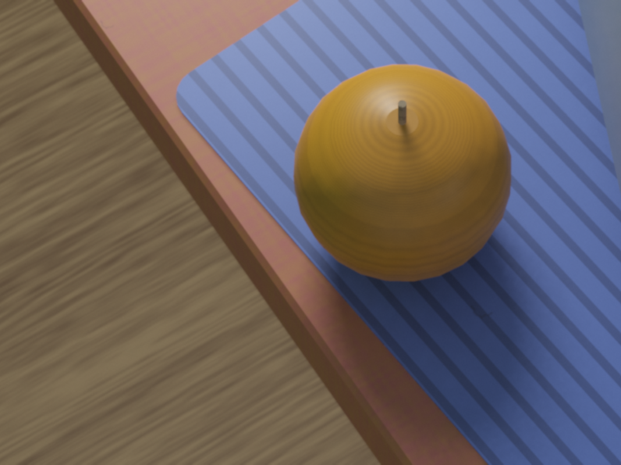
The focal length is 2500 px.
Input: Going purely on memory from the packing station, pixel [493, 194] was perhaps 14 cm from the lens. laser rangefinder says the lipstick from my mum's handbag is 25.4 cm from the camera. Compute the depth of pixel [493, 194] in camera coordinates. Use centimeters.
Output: 75.1 cm.
